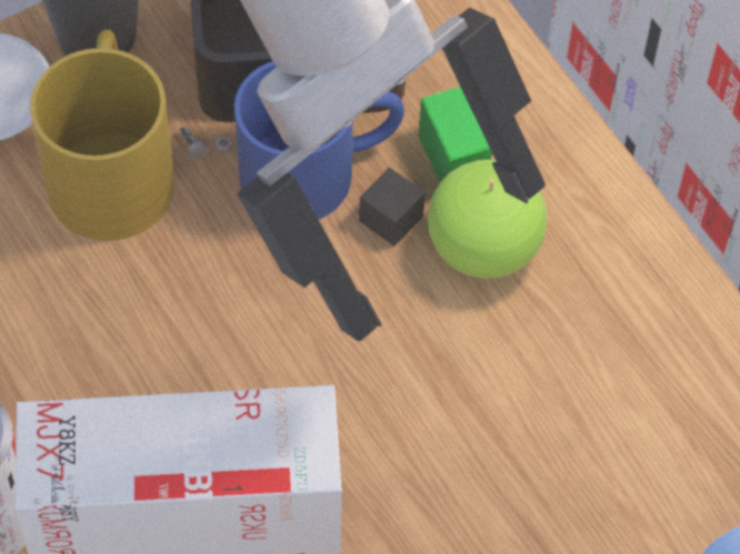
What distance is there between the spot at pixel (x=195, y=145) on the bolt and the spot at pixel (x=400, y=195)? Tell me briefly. Just about 14.2 centimeters.
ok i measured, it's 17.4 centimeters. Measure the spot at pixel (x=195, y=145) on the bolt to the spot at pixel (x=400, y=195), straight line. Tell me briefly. Straight line: 17.4 centimeters.
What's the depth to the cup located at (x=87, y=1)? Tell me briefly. The depth is 172.4 centimeters.
